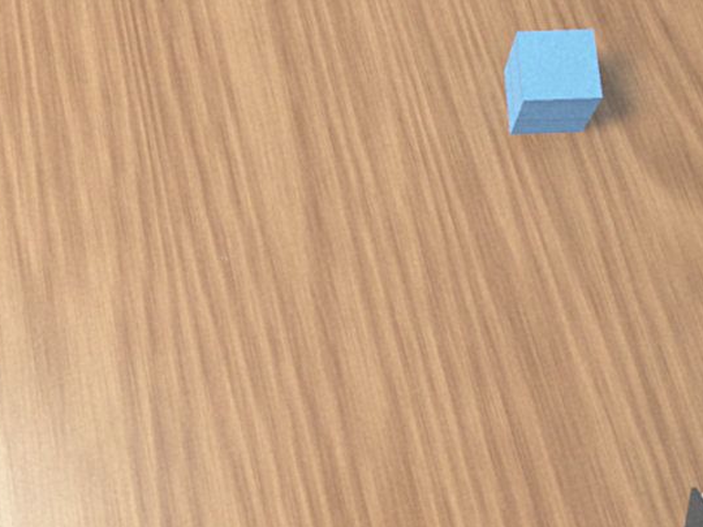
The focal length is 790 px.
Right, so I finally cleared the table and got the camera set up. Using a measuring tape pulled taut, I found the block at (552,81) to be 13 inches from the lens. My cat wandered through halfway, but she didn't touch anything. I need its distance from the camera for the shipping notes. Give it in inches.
The camera is 13 inches from the block at (552,81).

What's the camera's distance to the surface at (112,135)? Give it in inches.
14.3 inches.

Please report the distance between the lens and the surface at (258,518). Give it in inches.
The camera is 12.3 inches from the surface at (258,518).

